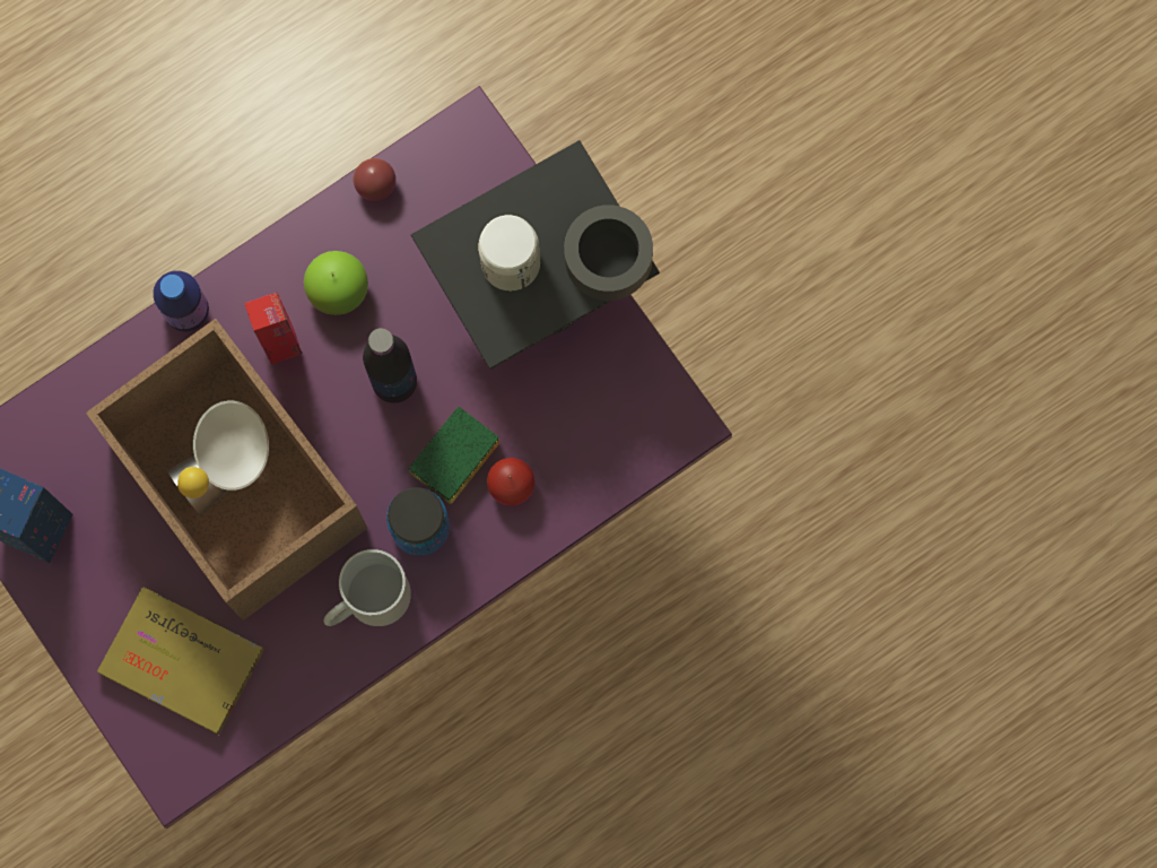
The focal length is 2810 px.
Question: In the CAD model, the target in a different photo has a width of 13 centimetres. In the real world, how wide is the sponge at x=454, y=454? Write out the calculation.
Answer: Depth ≈ 362.9 cm
Endpoints: (432, 437), (476, 472)
Size in the image = √((476 − 432)² + (472 − 437)²) = 56 px
Real size = depth × size in the image / focal length = 362.9 × 56 / 2810 = 7.2 cm
